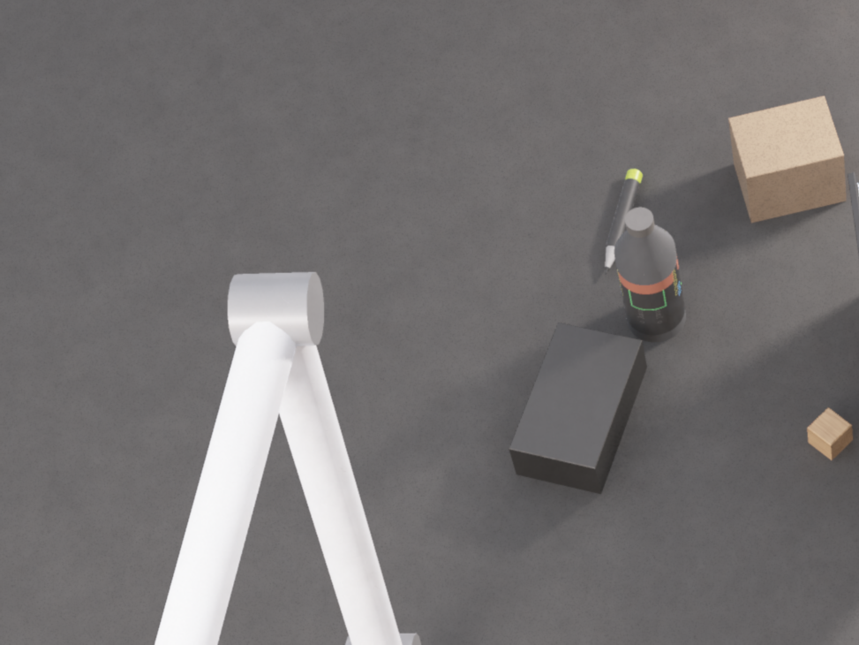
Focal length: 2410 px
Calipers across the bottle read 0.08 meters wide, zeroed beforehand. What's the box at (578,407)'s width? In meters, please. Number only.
0.13
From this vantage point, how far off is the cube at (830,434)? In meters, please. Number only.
3.17
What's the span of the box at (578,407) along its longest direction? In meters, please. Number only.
0.22
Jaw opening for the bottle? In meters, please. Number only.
0.08
